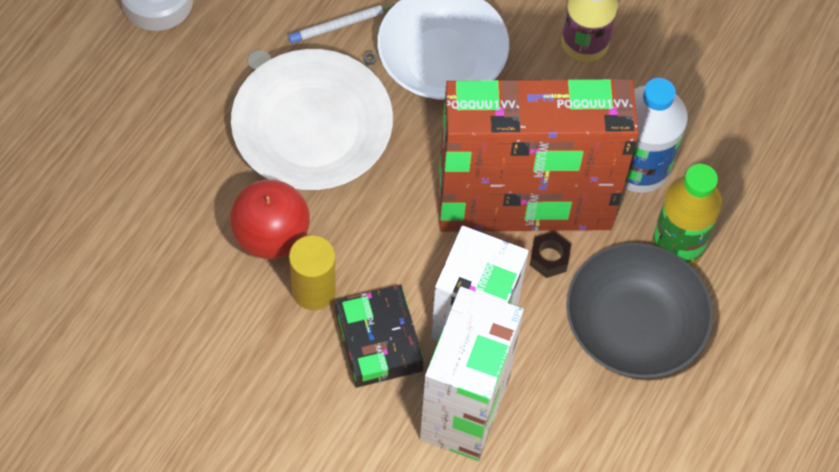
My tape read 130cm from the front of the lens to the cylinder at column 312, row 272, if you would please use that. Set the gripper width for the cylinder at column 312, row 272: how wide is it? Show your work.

Depth = 130.0 cm (from the question)
Edges: (291, 273), (334, 272)
Apparent size = √((334 − 291)² + (273 − 272)²) = 43 px
Focal length ≈ 1790 px
True size = depth × apparent size ÷ focal length = 130.0 × 43 ÷ 1790 = 3.1 cm
